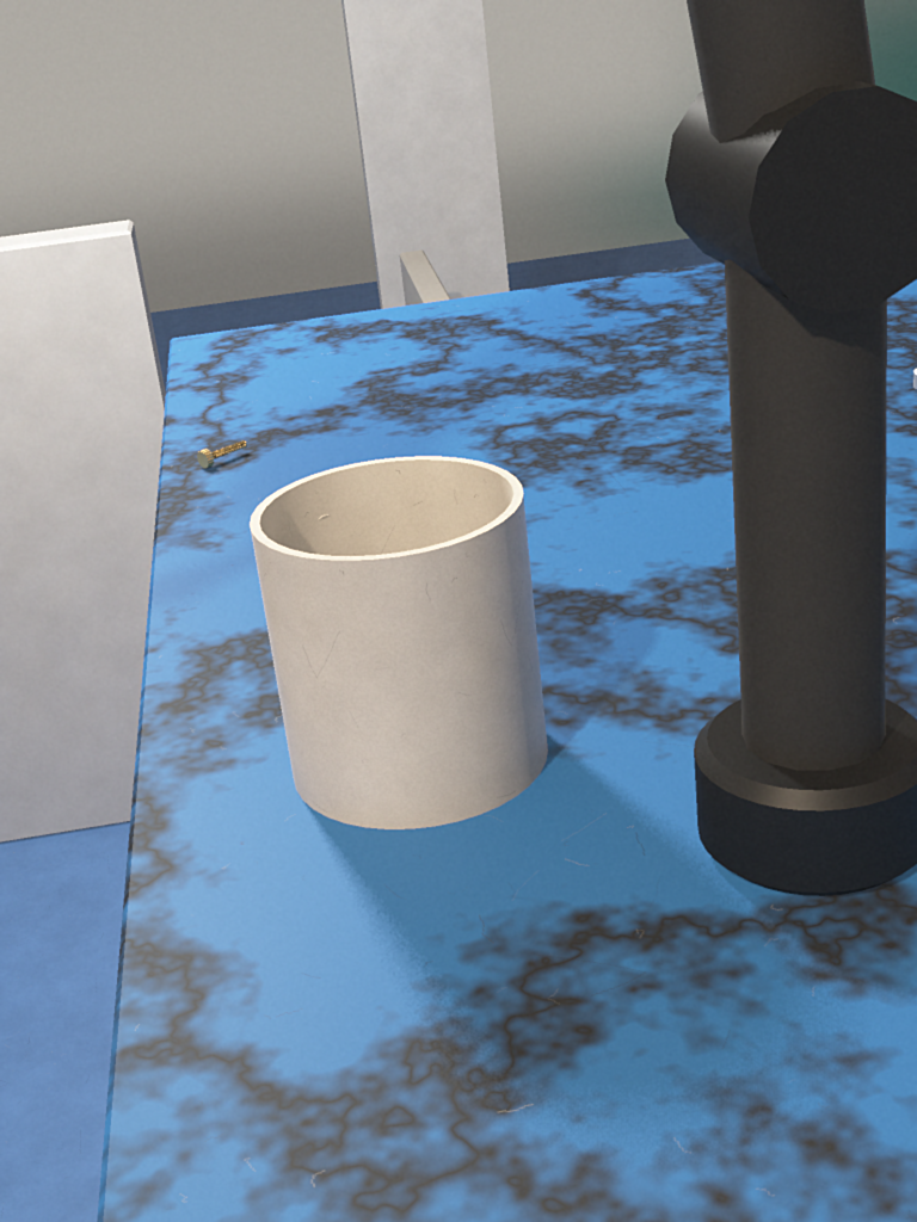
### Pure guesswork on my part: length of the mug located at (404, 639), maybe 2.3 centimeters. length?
Estimated 12.7 centimeters.

